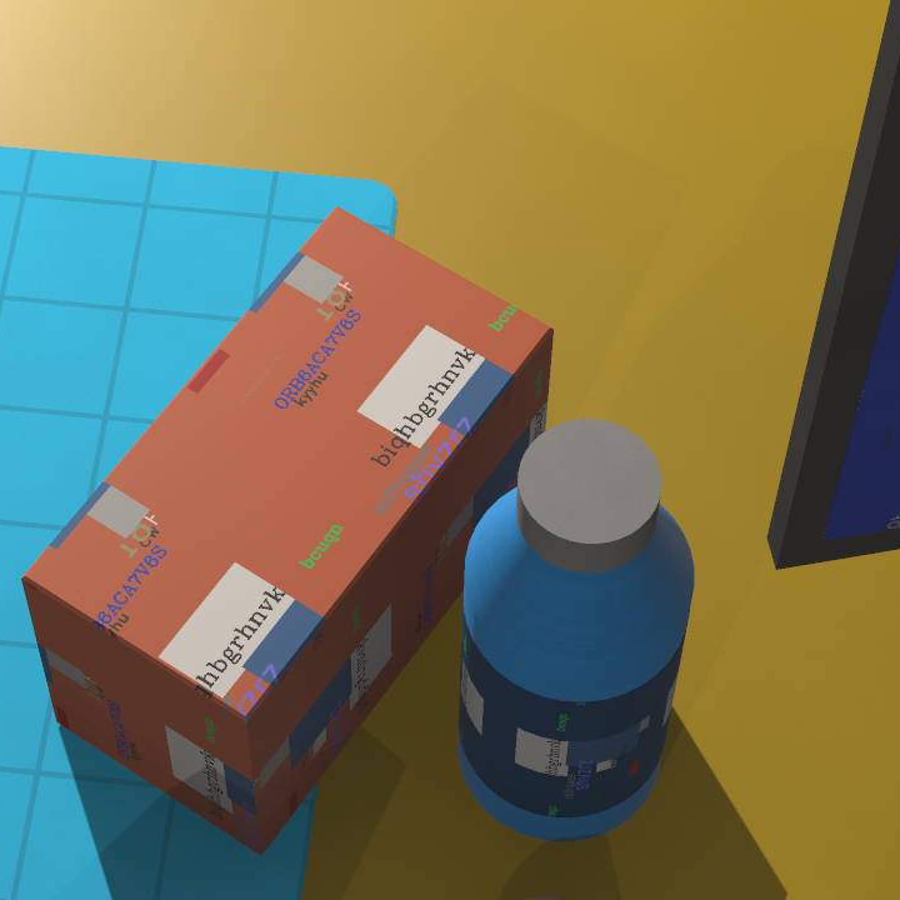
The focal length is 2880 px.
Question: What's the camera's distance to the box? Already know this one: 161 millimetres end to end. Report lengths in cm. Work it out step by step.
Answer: Physical span ≈ 16.1 cm (from the question)
Edge pixels: (111, 757), (471, 283)
Apparent span = sqrt((471 - 111)^2 + (757 - 283)^2) = 595 px
Distance from the camera = focal length * physical span / apparent span = 2880 * 16.1 / 595 = 77.9 cm
